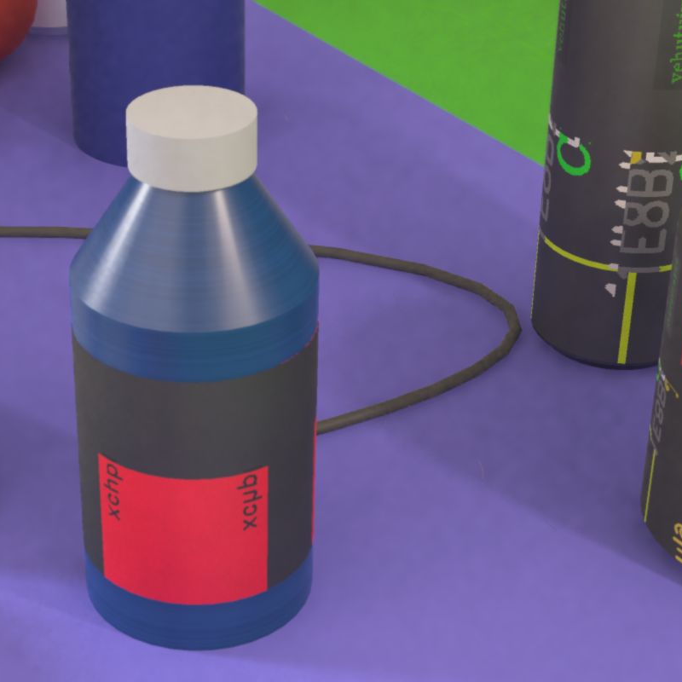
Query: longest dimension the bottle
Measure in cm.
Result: close to 14.1 cm
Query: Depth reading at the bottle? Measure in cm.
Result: The depth is 42.2 cm.
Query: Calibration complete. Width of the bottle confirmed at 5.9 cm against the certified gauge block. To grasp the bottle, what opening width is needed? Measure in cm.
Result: 5.9 cm wide.
